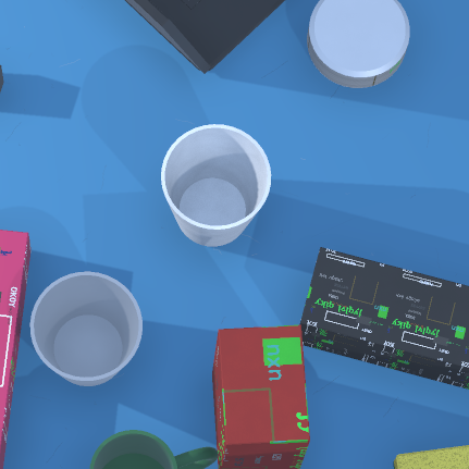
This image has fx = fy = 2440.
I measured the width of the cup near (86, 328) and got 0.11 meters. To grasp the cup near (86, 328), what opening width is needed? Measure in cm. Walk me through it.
True size ≈ 11.0 cm (as stated)
No estimate is needed, so the answer is 11.0 cm.
